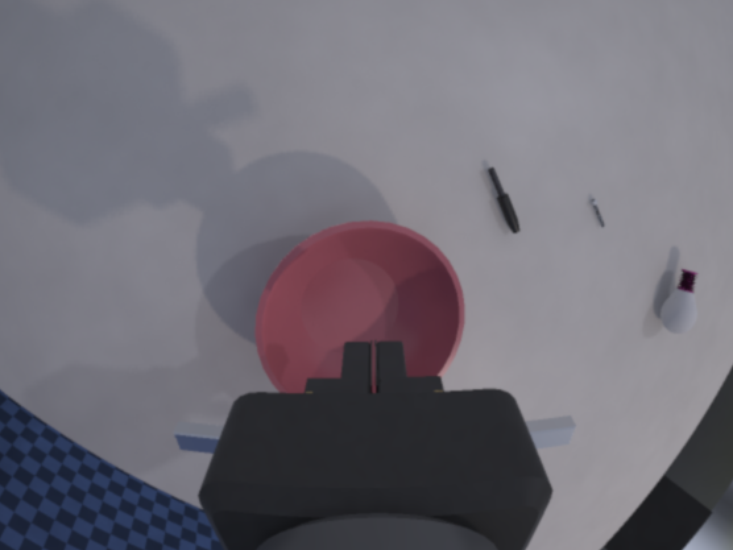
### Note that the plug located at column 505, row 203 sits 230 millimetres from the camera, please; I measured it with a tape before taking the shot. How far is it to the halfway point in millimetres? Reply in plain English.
Going by the figure you gave, it's 115 millimetres.

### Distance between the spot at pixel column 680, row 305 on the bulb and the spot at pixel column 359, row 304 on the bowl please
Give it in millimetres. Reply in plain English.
The straight-line distance between the spot at pixel column 680, row 305 on the bulb and the spot at pixel column 359, row 304 on the bowl is 267 millimetres.

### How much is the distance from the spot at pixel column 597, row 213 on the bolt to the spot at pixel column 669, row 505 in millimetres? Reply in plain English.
Between the spot at pixel column 597, row 213 on the bolt and the spot at pixel column 669, row 505, the distance is 2256 millimetres.

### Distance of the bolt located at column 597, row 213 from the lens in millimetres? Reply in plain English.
The depth at the bolt located at column 597, row 213 is 254 millimetres.

